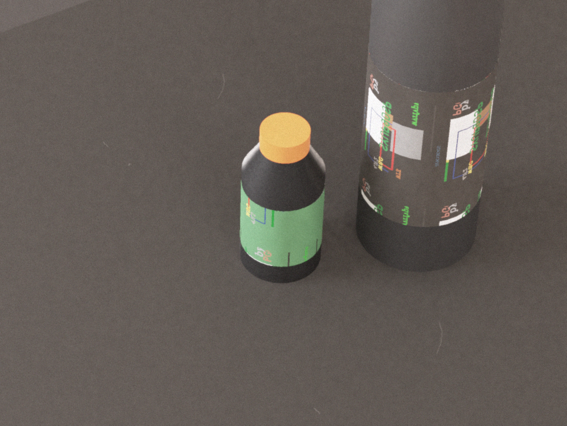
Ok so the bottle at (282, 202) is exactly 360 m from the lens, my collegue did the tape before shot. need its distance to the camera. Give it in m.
It looks closer to 1.34 m, so I'd double-check that 360 m.
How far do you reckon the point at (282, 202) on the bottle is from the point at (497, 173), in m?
~0.19 m.
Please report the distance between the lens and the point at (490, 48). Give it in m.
~1.29 m.
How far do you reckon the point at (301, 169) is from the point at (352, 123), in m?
~0.16 m.
